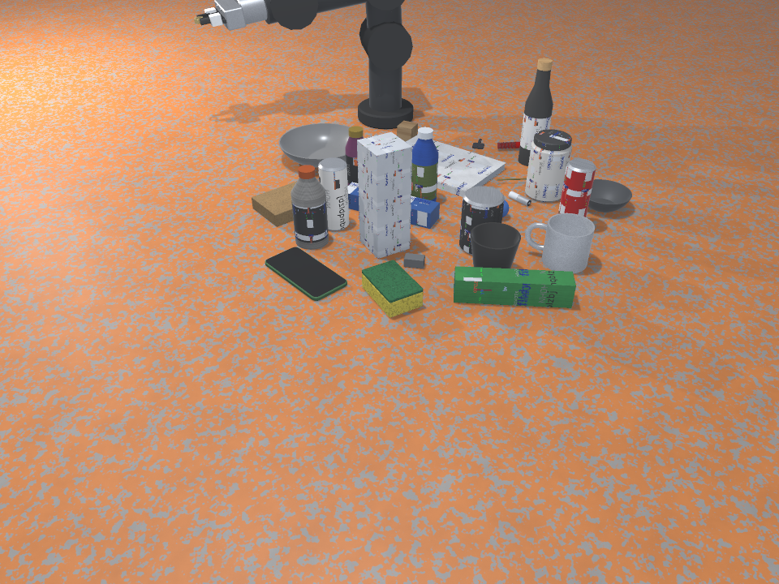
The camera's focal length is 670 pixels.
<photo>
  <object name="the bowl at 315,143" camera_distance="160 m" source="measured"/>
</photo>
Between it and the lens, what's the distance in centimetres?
That 160 m doesn't fit this picture. I'd estimate 159.9 centimetres.
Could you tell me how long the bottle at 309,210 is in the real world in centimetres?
15.7 centimetres
